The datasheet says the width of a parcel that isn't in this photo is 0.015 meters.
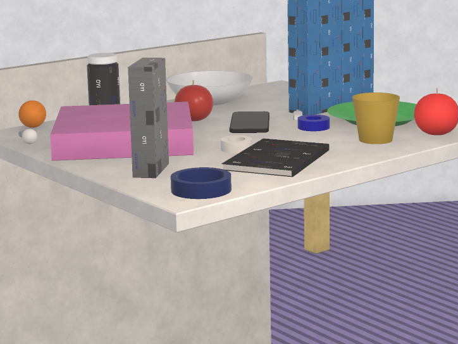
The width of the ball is 0.05 meters.
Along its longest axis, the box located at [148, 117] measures 0.2 meters.
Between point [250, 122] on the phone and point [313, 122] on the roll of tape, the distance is 0.13 meters.
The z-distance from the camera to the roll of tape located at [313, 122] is 2.05 meters.
